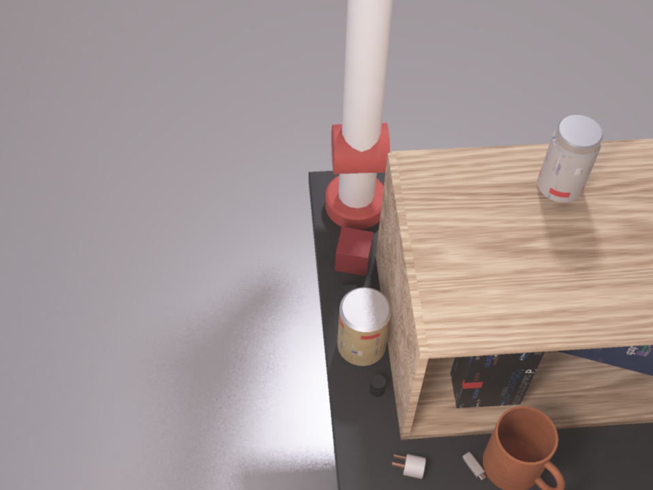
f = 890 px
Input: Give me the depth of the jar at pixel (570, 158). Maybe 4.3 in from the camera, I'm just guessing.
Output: 44.1 in.
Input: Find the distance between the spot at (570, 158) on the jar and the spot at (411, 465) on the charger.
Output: 18.2 in.
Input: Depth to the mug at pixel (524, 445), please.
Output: 49.7 in.
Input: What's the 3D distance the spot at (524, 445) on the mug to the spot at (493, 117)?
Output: 54.1 in.
